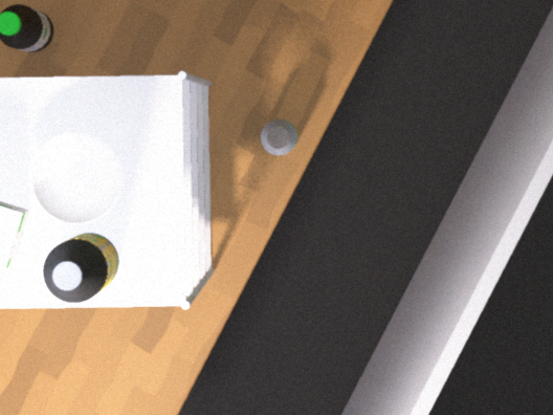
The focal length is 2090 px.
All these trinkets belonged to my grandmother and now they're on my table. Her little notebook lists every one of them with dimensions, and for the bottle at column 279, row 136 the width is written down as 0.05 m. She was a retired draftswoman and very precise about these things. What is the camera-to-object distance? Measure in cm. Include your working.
Real size ≈ 5.0 cm (as stated)
Edges: (261, 137), (296, 137)
Apparent size = 296 - 261 = 35 px
Depth = focal length × real size / apparent size = 2090 × 5.0 / 35 = 298.6 cm
